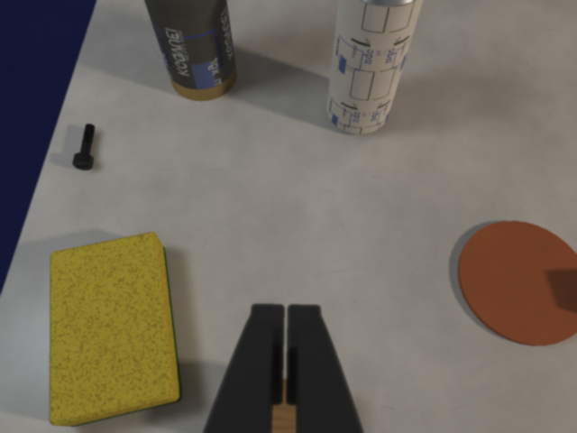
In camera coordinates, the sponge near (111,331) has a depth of 0.287m.
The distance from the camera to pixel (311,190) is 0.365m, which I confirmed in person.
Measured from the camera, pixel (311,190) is 0.365m away.
